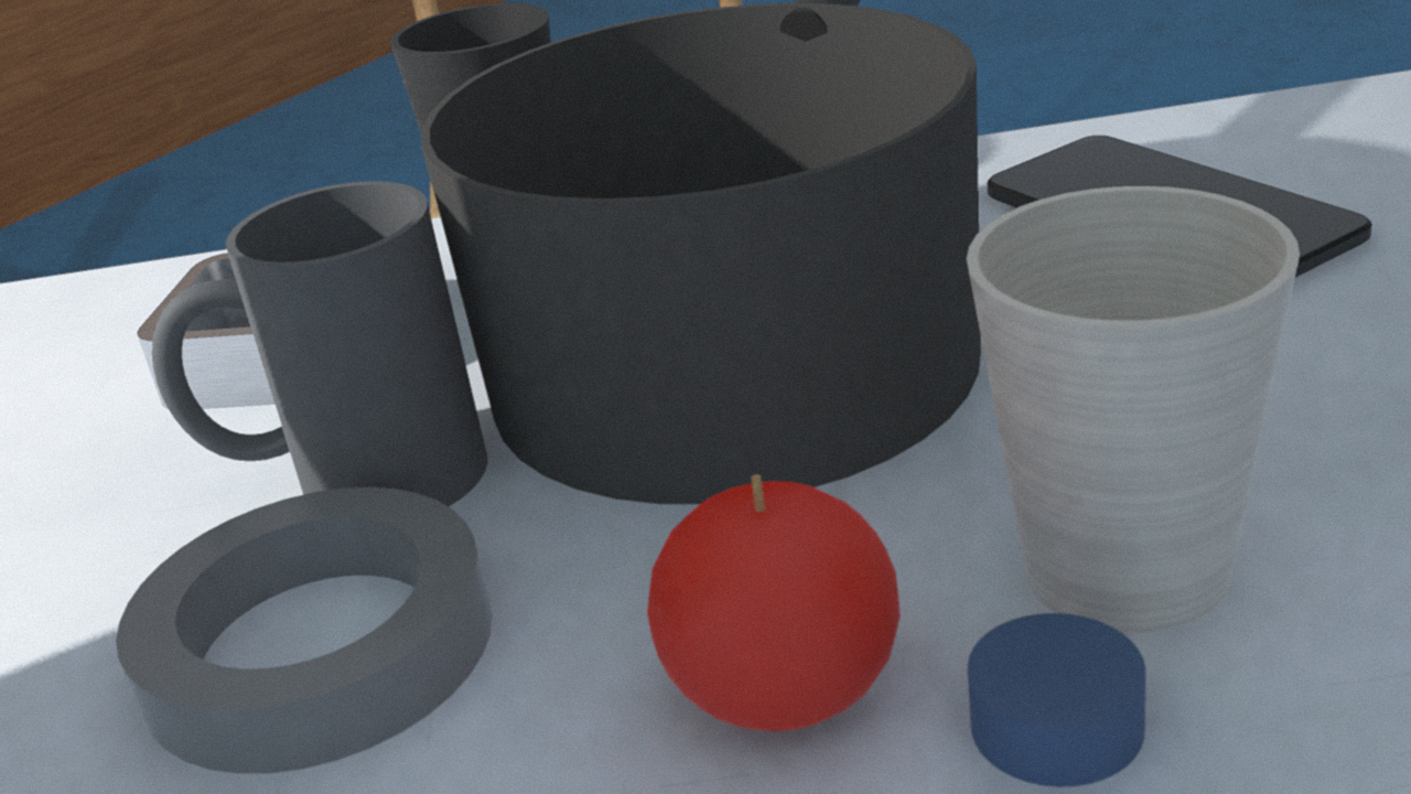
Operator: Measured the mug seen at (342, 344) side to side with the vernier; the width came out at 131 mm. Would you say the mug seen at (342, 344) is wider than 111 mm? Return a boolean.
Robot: true
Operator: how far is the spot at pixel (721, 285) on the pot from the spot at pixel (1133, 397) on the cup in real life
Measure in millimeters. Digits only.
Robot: 180
